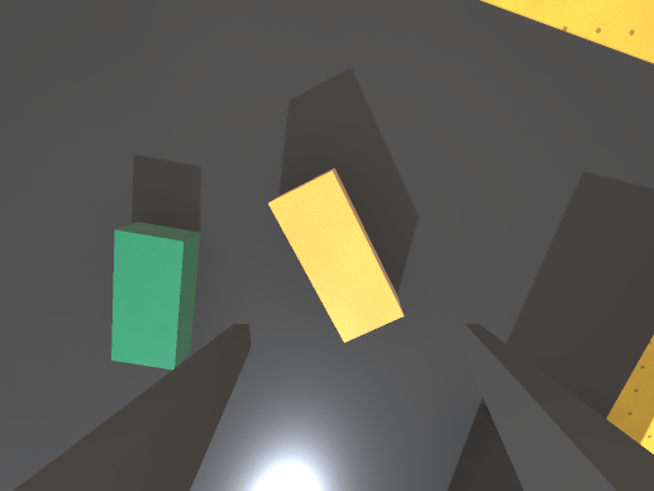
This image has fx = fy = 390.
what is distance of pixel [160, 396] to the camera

Roughly 81mm.

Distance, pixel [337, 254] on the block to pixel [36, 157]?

Roughly 163mm.

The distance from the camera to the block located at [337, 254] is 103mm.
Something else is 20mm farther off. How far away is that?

123mm.

